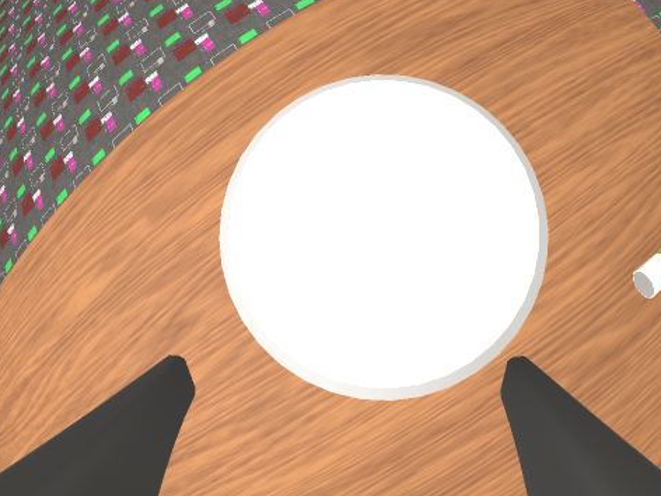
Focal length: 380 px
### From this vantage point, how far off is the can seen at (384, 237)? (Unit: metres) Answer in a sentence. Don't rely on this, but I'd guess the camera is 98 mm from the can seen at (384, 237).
Its depth is about 0.074 m.

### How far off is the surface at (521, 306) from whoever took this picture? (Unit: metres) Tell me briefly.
Approximately 0.069 m.

